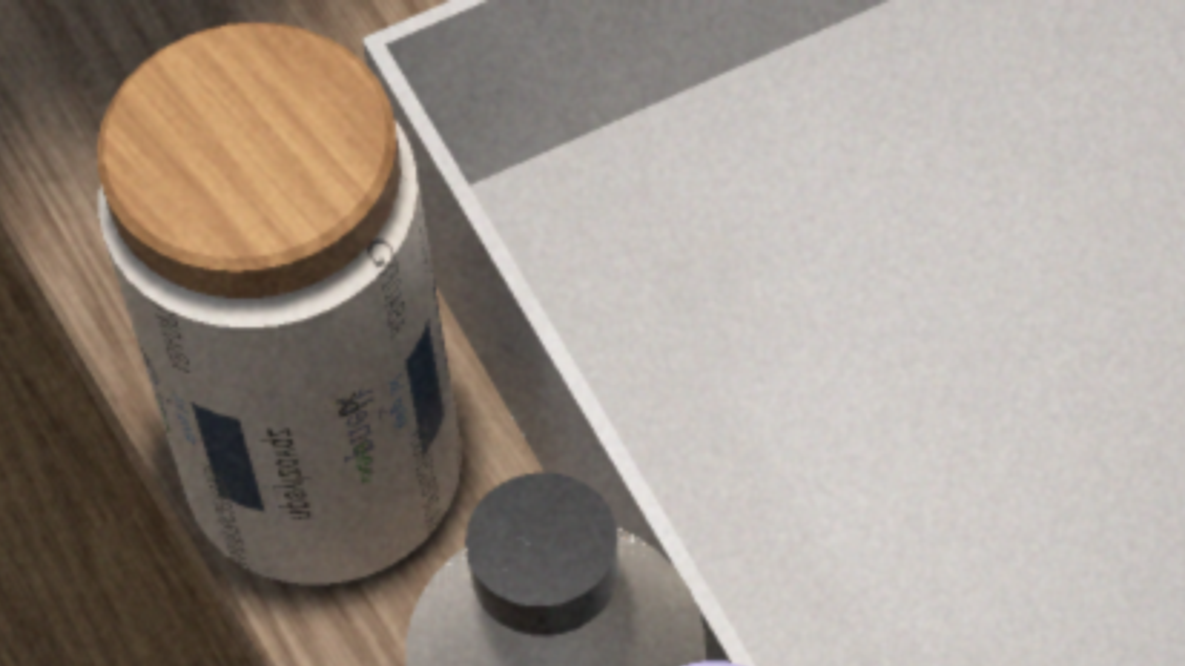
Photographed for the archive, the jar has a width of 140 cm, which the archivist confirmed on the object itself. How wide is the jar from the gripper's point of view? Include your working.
140 cm can't be right, so I'll go by the picture.
Distance from the camera ≈ 74.6 cm
Edge pixels: (142, 348), (429, 257)
Size in pixels = √((429 − 142)² + (348 − 257)²) = 301 px
Focal length ≈ 3330 px
True size = distance from the camera × size in pixels / focal length = 74.6 × 301 / 3330 = 6.7 cm
